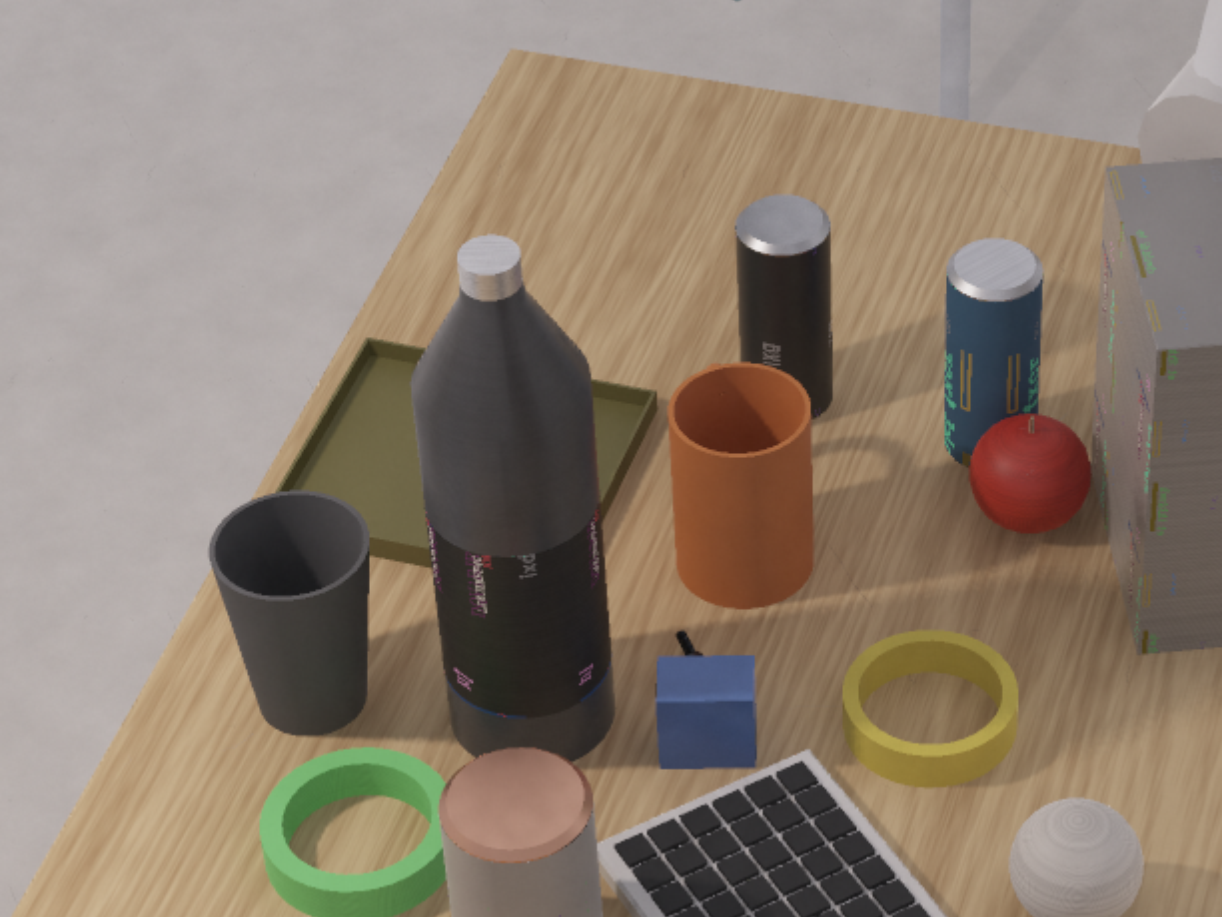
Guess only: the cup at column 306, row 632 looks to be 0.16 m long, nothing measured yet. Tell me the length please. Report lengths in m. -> About 0.13 m
